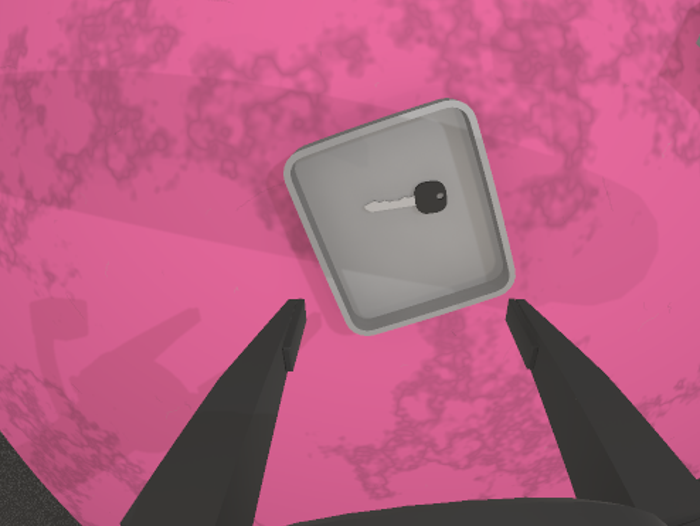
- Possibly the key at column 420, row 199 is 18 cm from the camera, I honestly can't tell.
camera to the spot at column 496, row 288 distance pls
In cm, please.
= 25.2
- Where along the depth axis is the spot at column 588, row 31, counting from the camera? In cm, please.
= 19.7
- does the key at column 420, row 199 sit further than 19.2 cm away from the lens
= yes
